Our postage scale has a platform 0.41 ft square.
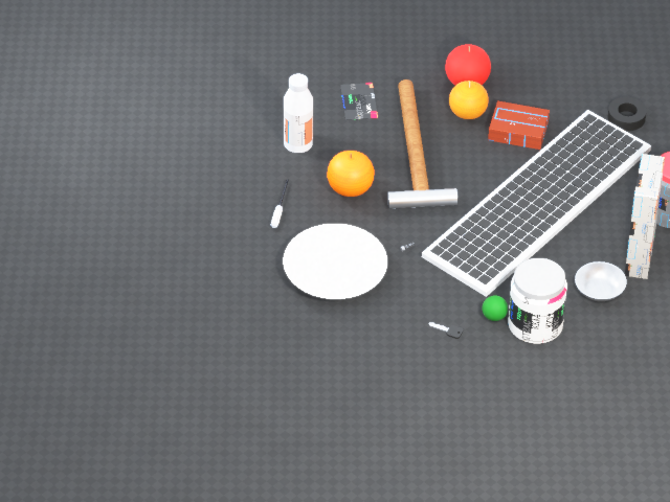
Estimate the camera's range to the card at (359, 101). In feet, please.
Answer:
15.9
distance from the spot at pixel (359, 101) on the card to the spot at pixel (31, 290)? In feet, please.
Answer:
2.2
